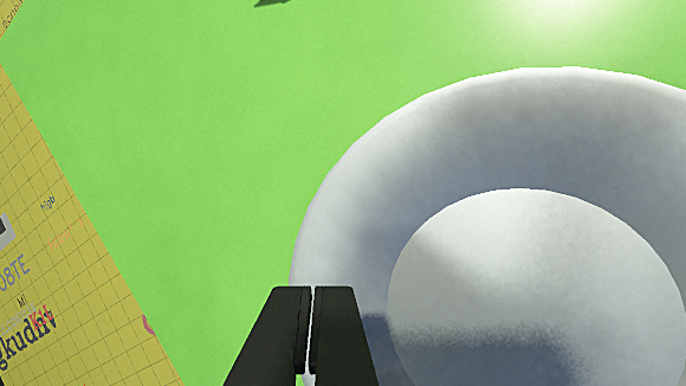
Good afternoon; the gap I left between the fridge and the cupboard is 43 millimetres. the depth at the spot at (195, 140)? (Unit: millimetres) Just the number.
186
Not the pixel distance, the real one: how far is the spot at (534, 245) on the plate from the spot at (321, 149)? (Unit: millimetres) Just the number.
85
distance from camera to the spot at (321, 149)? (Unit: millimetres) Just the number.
163
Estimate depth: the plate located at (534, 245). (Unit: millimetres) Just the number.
132
